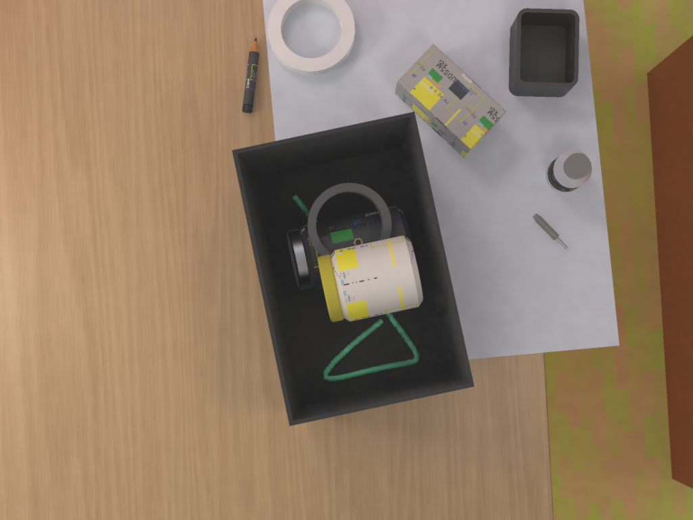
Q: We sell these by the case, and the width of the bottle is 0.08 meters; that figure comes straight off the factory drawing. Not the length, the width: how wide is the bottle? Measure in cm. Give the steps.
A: True span = 8.0 cm (from the question)
There's nothing to calculate: the width is 8.0 cm.
